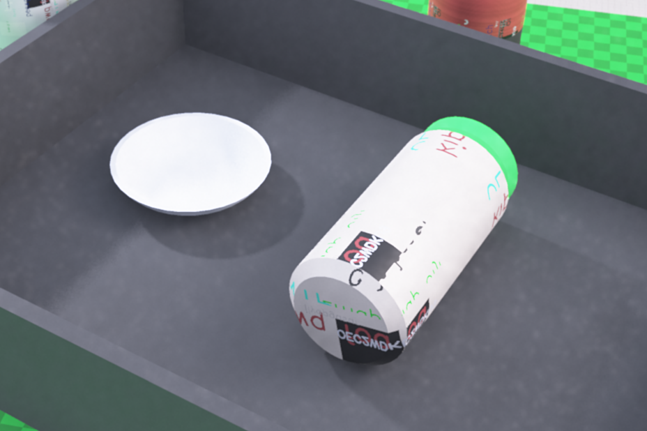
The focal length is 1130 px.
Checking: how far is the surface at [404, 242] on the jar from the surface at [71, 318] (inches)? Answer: 6.7 inches
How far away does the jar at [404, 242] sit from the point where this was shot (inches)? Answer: 20.2 inches
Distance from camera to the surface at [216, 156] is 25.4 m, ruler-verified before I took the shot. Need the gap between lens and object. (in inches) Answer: I think there's been a mix-up: it looks like 25.4 inches, not 25.4 m.
